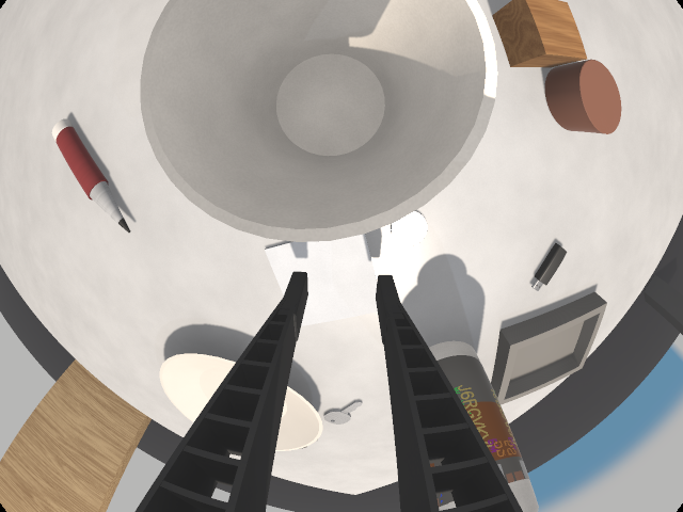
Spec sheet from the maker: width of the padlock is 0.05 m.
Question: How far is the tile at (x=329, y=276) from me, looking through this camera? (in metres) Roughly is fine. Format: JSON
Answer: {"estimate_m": 0.15}

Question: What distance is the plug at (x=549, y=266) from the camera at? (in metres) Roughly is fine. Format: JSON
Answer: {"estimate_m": 0.14}

